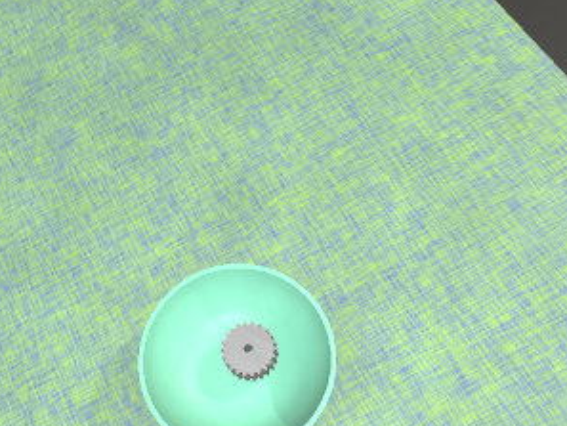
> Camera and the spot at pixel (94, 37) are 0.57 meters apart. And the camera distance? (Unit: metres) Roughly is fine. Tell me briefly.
Based on your figure, 0.57 meters.
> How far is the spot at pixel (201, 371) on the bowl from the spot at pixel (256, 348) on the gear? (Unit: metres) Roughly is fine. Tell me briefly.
Straight line: 0.05 meters.
